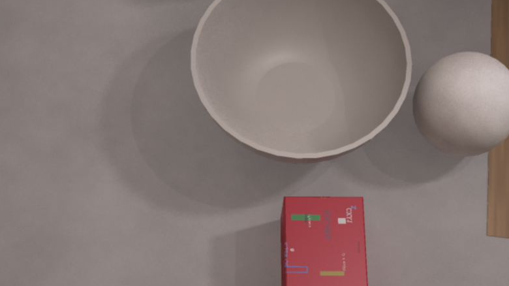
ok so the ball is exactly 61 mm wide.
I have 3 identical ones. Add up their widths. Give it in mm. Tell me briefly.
It works out to 183 mm.
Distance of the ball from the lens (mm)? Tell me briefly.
463 mm.
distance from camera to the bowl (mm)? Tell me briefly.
That's 535 mm.
